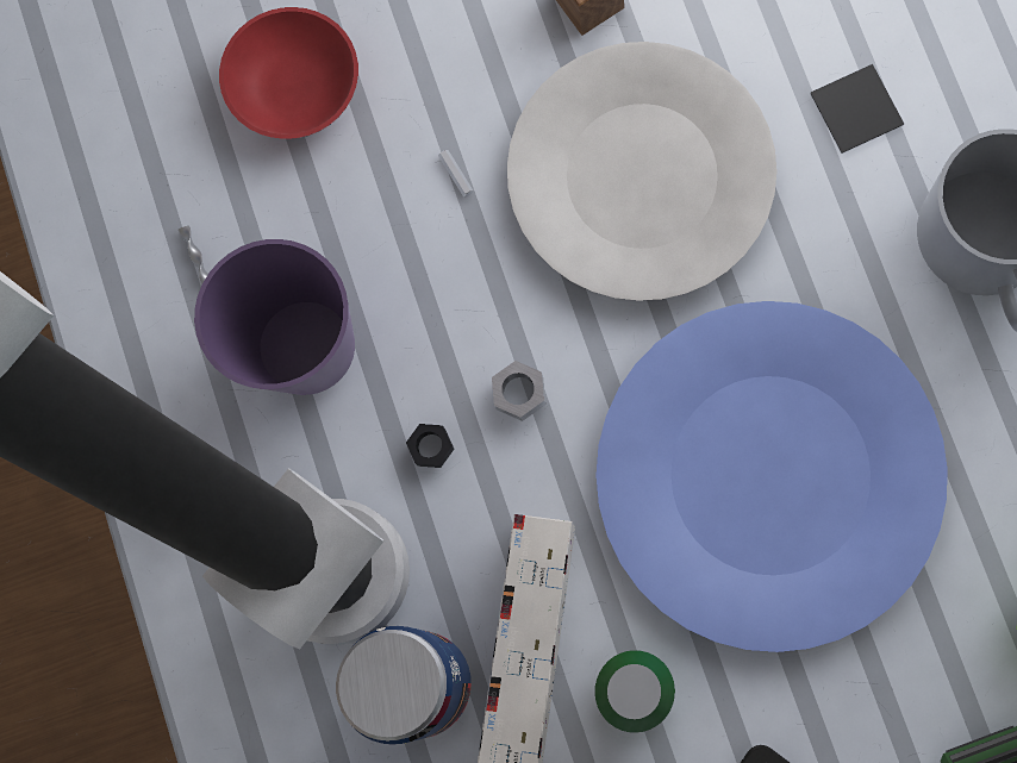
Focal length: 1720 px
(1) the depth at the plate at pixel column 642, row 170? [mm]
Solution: 1145 mm
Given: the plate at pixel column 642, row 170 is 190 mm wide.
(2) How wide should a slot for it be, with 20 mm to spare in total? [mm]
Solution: 210 mm
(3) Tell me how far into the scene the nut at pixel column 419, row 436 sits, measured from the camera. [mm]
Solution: 1184 mm
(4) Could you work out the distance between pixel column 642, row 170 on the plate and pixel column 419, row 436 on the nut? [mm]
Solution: 246 mm
